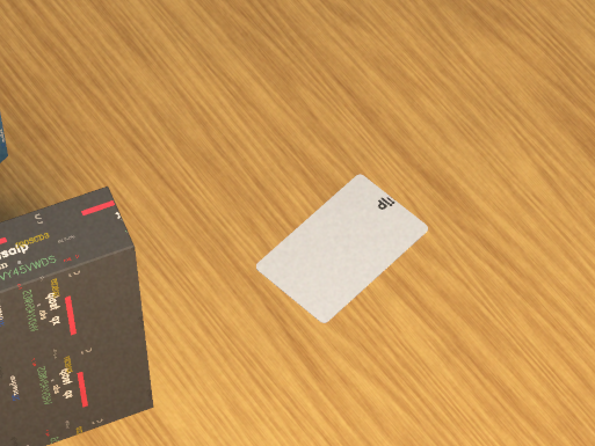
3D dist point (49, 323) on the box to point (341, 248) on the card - 0.22 m
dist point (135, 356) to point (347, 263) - 0.16 m
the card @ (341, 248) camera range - 1.51 m
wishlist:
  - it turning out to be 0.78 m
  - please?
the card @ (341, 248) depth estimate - 1.51 m
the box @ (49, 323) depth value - 1.34 m
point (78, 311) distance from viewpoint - 1.34 m
